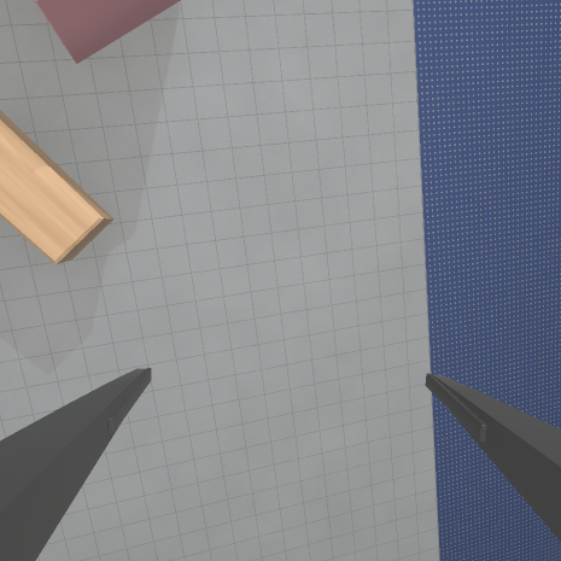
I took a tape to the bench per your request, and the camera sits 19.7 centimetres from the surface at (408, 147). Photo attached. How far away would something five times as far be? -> 98.5 centimetres.
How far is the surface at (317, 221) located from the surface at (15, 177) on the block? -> 12.1 centimetres.
